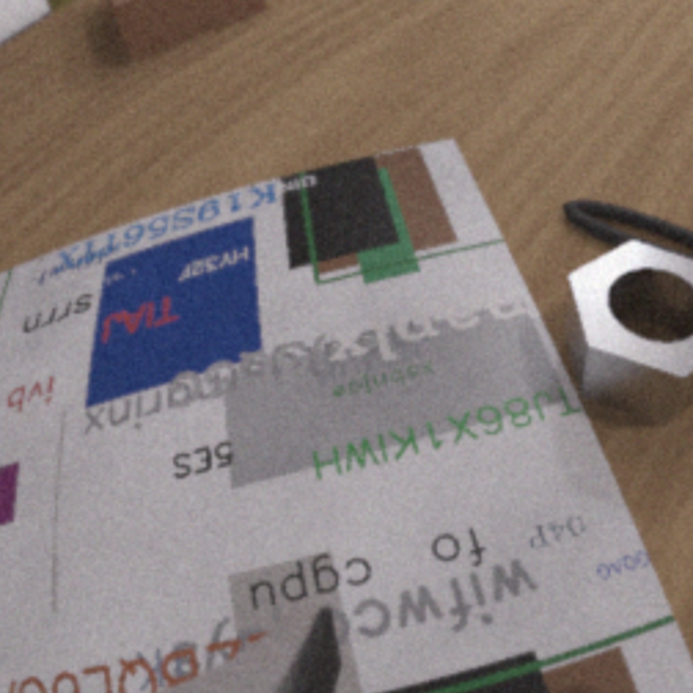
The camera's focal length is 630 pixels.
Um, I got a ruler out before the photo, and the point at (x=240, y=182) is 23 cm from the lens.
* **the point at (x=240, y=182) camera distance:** 23 cm
